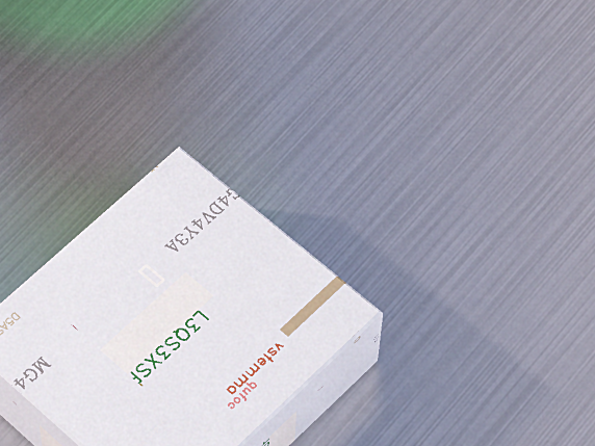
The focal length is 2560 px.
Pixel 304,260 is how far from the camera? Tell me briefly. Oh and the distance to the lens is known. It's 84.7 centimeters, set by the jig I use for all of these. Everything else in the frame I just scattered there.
Depth: 84.7 centimeters.
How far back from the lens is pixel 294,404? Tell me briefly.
82.8 centimeters from the camera.
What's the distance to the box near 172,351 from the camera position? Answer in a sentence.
It's 82.8 centimeters away.
